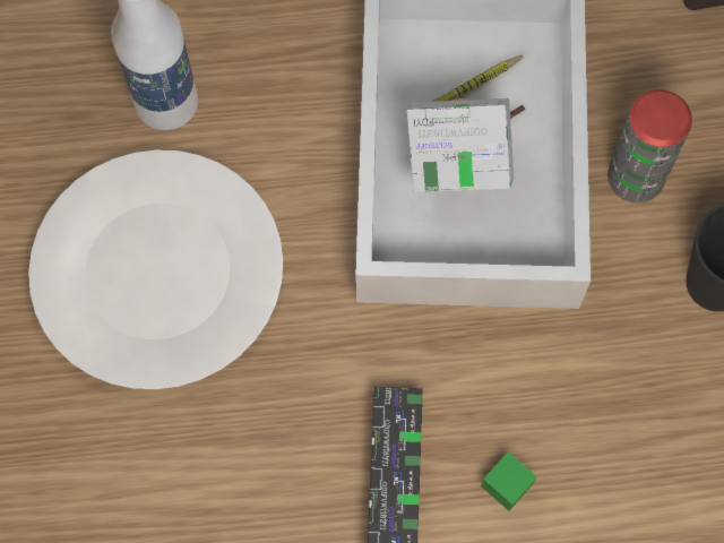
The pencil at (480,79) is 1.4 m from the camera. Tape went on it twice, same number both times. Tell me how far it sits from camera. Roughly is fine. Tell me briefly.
The pencil at (480,79) sits 1.4 m from the camera.
